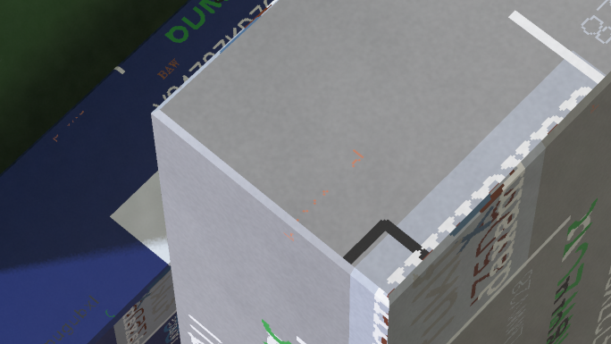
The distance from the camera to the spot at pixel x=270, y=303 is 31.5 centimetres.
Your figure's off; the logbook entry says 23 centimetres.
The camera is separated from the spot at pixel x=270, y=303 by 23 centimetres.
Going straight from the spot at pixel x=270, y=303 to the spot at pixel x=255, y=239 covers 1.1 centimetres.
